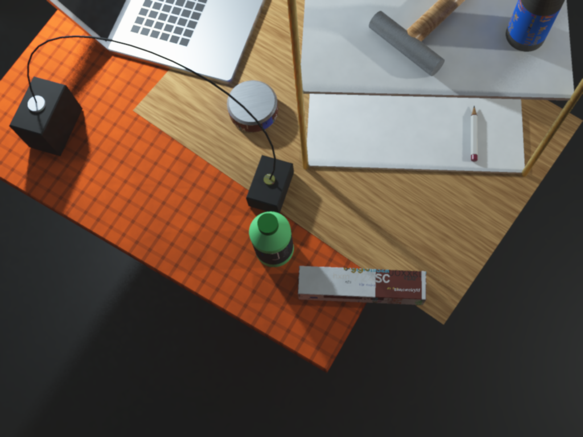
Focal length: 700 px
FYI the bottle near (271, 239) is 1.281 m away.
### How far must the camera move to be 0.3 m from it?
0.981 m

